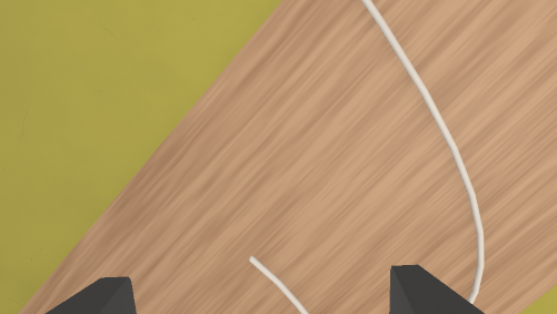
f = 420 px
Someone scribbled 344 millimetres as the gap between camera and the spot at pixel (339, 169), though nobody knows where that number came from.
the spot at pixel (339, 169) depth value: 287 millimetres
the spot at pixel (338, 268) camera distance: 311 millimetres
